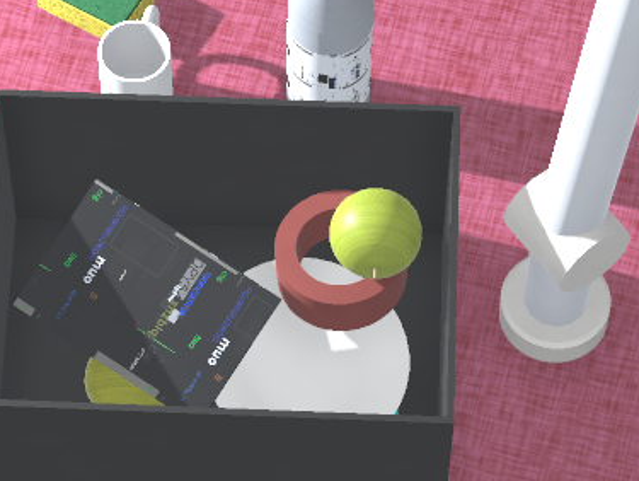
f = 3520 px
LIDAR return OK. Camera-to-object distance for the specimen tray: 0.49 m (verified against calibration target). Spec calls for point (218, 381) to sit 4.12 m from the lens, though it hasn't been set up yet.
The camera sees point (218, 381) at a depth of 2.97 m.
